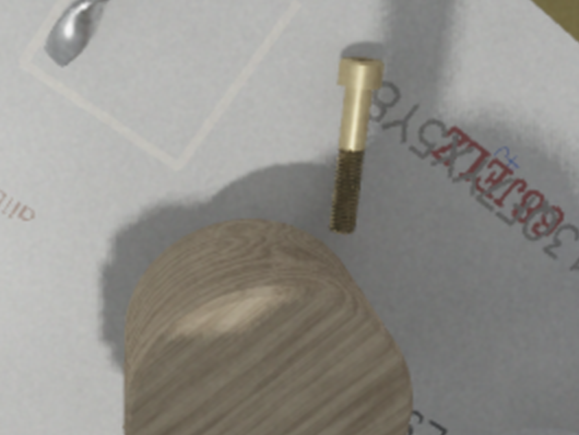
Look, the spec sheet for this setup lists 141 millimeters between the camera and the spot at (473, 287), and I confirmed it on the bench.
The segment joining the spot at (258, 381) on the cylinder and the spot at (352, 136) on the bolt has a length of 41 millimeters.
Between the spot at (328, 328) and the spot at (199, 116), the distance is 40 millimeters.
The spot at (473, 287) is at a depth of 141 millimeters.
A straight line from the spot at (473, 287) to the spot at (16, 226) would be 82 millimeters long.
